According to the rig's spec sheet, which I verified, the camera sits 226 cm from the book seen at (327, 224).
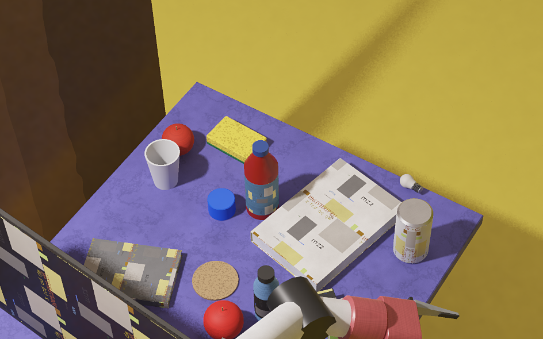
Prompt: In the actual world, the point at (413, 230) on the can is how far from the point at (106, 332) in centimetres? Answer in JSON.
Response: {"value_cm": 62}

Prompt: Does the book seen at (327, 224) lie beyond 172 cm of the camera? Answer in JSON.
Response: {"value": true}

